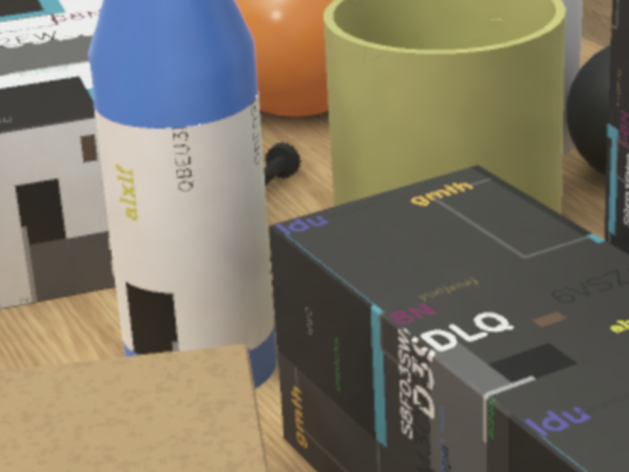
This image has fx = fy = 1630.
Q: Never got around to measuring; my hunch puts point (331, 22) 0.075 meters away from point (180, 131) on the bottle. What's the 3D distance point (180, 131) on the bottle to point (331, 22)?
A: ~0.093 meters
